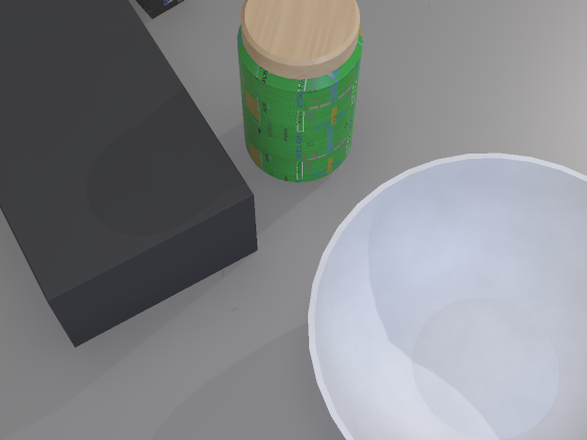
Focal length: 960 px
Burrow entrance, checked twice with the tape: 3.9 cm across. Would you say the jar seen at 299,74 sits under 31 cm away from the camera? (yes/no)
no
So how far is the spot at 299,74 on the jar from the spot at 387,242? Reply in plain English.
The Euclidean distance from the spot at 299,74 on the jar to the spot at 387,242 measures 10.5 cm.
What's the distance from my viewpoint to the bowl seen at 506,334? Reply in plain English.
The bowl seen at 506,334 sits 51.1 cm from the camera.
